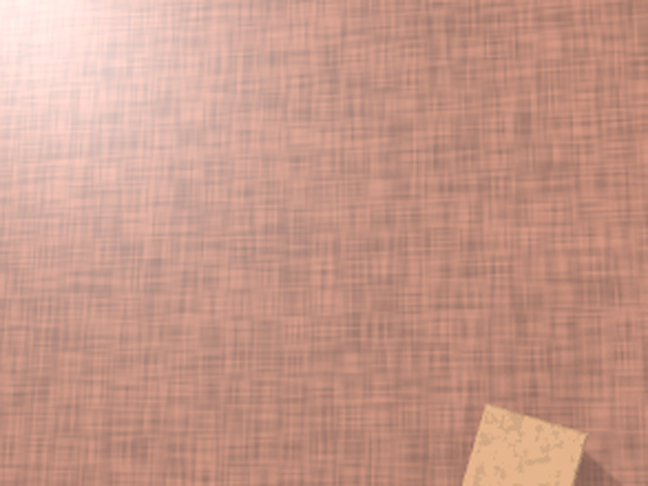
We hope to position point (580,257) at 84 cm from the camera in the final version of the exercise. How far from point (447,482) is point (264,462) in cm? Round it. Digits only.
7
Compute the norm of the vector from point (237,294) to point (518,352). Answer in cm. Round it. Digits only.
11
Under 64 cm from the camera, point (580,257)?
yep
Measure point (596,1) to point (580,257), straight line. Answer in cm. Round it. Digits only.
11
